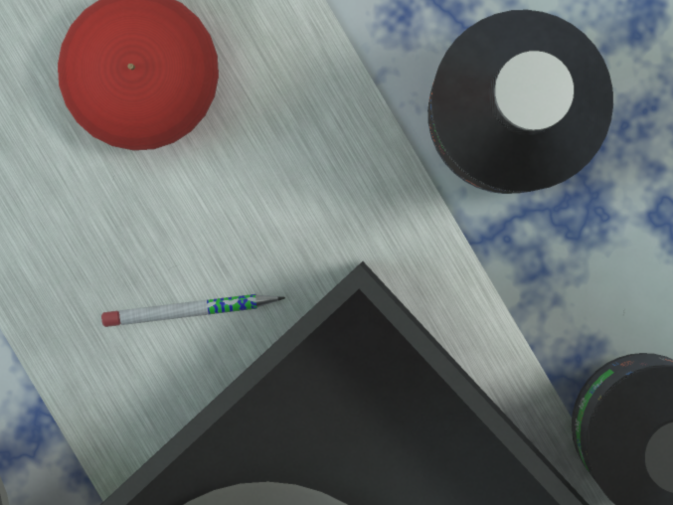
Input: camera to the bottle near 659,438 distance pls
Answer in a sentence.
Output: The bottle near 659,438 sits about 1.34 metres away.
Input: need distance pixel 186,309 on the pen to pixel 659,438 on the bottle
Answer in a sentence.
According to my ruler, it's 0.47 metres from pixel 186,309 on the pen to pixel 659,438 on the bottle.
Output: I get 0.47 metres.
